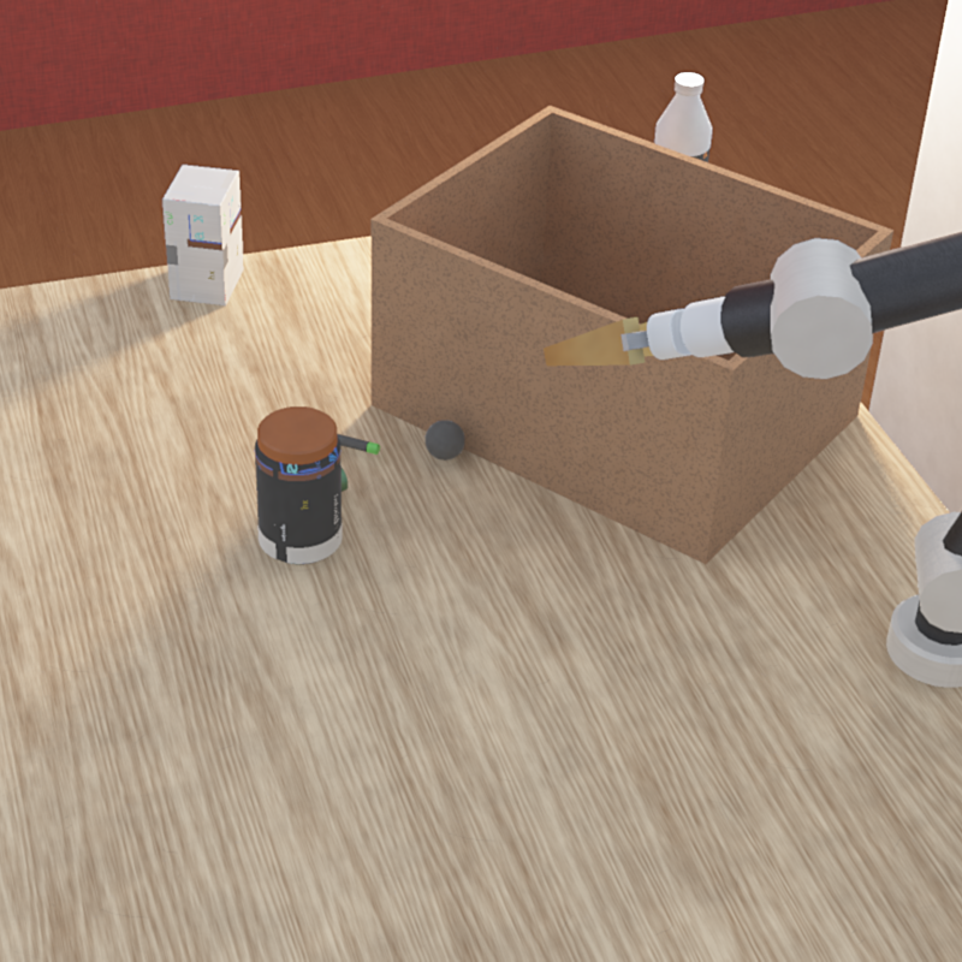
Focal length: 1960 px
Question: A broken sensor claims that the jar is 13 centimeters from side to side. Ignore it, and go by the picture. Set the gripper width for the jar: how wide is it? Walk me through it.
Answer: Distance from the camera ≈ 176.3 cm
Edge pixels: (256, 485), (340, 485)
Apparent span = 340 - 256 = 84 px
Real span = distance from the camera · apparent span / focal length = 176.3 · 84 / 1960 = 7.6 cm
